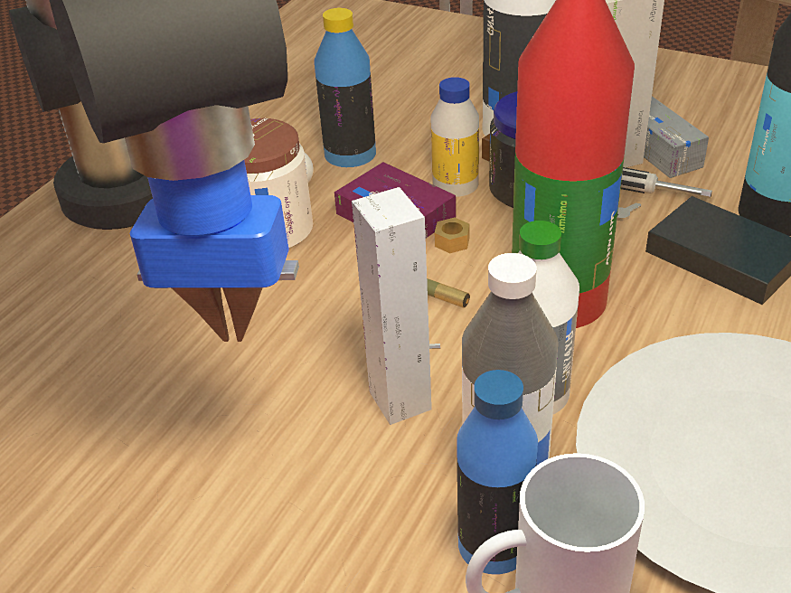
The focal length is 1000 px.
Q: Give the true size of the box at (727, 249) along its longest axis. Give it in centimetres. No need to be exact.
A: 13 centimetres.
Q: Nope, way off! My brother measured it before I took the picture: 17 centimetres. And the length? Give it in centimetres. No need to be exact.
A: 17 centimetres.
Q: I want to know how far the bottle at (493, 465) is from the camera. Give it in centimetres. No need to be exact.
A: 81 centimetres.
